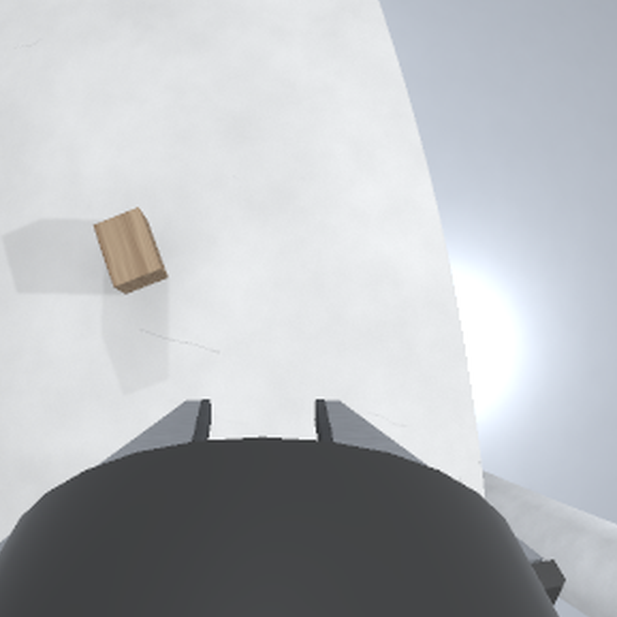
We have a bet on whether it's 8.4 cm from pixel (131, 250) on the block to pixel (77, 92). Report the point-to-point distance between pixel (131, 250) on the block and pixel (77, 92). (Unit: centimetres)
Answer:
11
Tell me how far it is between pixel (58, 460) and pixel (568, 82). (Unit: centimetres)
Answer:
127.9
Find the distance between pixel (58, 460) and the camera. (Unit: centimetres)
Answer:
23.6
